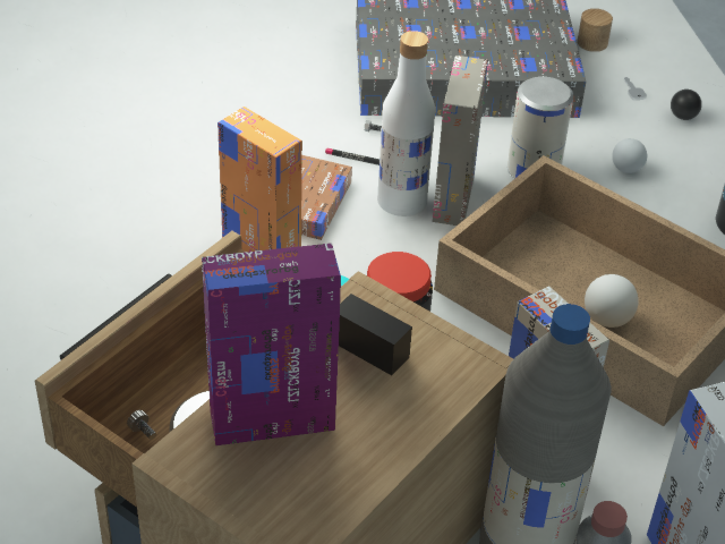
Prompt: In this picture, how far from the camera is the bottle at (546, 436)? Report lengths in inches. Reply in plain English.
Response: The depth at the bottle at (546, 436) is 46 in.

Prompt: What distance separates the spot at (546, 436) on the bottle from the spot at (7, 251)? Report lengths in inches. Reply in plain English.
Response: The segment joining the spot at (546, 436) on the bottle and the spot at (7, 251) has a length of 29 in.

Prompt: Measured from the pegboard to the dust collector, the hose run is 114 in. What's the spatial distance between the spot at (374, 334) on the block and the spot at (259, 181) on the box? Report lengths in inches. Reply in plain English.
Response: Straight-line distance, the spot at (374, 334) on the block to the spot at (259, 181) on the box: 15 in.

